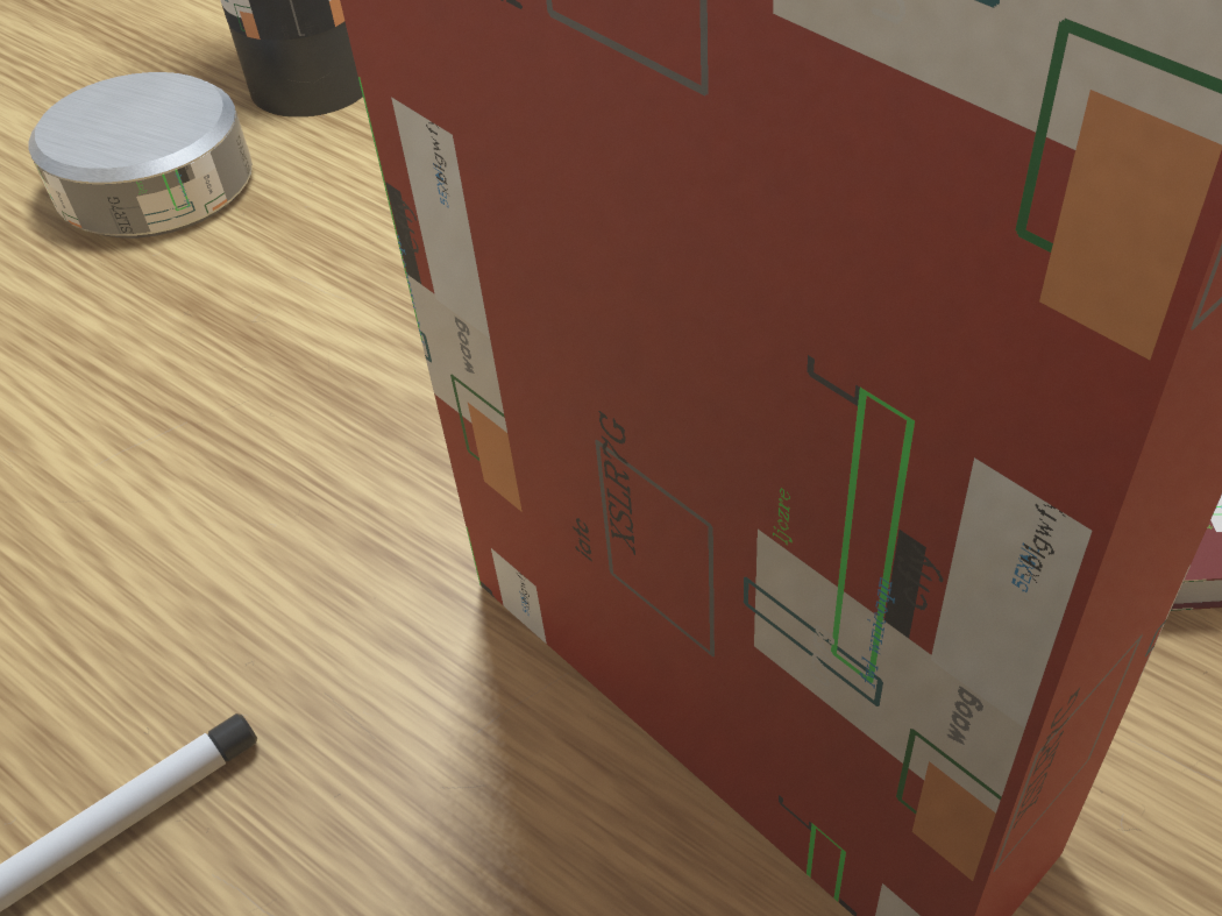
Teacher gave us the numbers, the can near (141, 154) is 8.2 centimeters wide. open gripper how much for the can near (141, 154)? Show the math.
Real size = 8.2 cm, as given
So the width is 8.2 cm.
